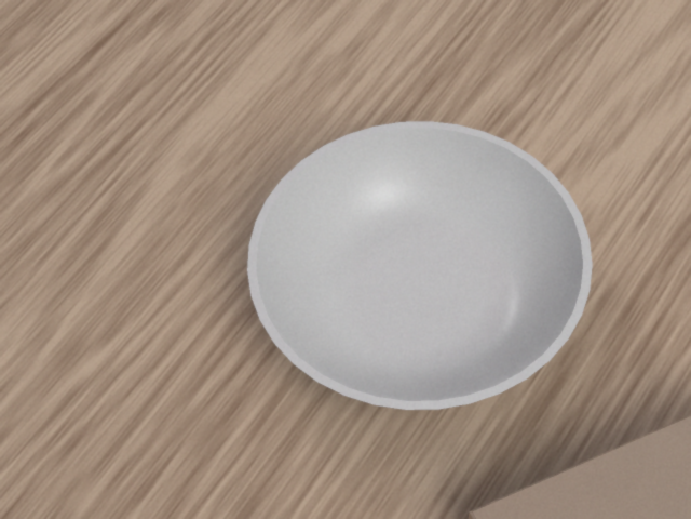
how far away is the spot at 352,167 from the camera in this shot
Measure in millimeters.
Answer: 468 mm
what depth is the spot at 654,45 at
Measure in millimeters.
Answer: 519 mm
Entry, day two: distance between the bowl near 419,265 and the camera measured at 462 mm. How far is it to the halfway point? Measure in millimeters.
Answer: 231 mm
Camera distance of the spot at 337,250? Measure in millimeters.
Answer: 465 mm
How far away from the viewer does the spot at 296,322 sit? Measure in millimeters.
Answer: 440 mm
